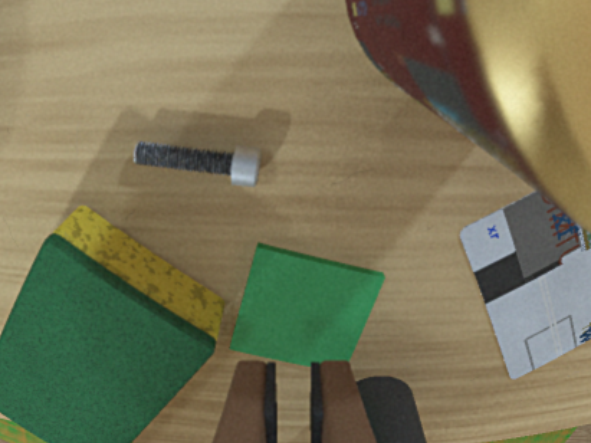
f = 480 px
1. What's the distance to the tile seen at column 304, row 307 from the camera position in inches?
Approximately 6.7 inches
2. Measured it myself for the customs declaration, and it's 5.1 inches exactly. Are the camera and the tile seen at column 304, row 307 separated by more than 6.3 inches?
Nope
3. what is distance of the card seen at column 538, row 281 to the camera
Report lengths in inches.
Approximately 5.1 inches
